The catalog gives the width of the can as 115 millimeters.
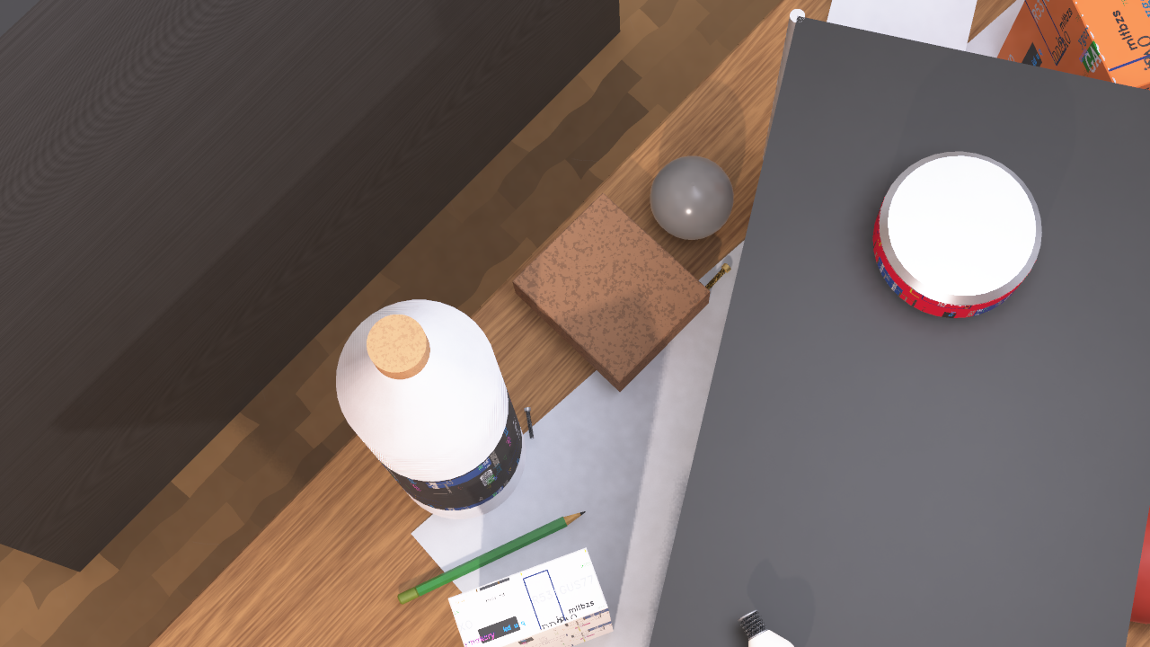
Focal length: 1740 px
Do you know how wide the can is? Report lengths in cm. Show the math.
Actual size ≈ 11.5 cm (as stated)
There's nothing to calculate: the width is 11.5 cm.
